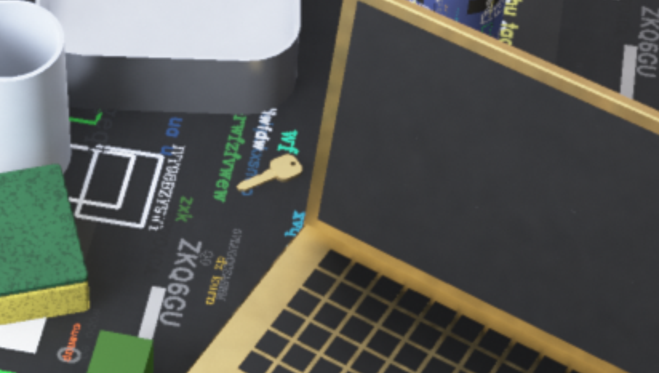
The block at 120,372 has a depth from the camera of 115.6 centimetres.
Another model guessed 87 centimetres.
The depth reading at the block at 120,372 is 115.6 centimetres.
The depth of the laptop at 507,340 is 121.4 centimetres.
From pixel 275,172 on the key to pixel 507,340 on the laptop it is 20 centimetres.
